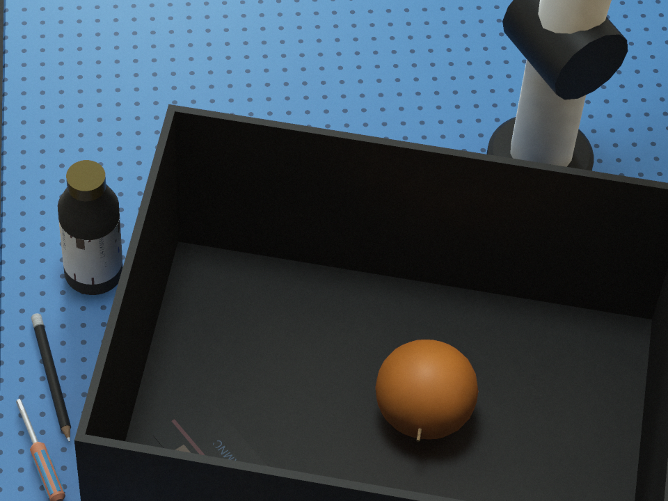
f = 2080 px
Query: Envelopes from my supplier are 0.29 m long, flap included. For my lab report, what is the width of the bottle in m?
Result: 0.05
